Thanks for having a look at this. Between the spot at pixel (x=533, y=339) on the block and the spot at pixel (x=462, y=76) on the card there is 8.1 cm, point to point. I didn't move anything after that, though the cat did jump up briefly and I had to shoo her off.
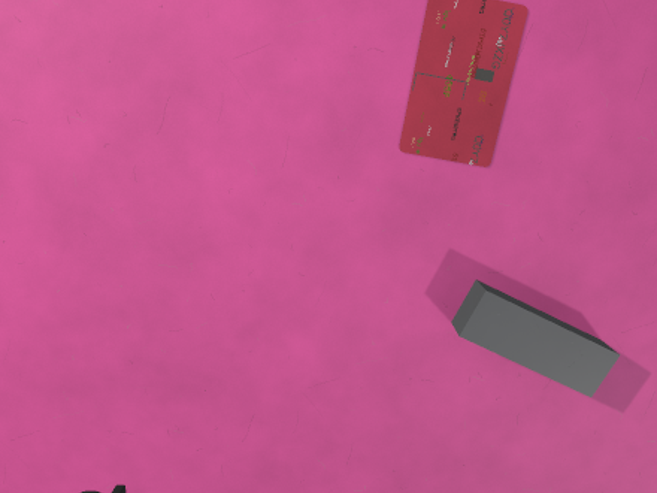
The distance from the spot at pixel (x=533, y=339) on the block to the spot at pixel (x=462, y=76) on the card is 8.1 cm.
